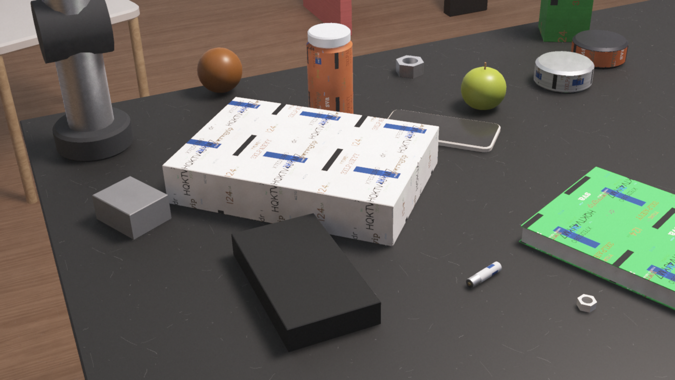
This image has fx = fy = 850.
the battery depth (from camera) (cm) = 86.6
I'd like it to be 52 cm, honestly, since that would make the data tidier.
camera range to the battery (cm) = 86.6
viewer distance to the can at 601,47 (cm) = 130
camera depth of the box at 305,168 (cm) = 97.2
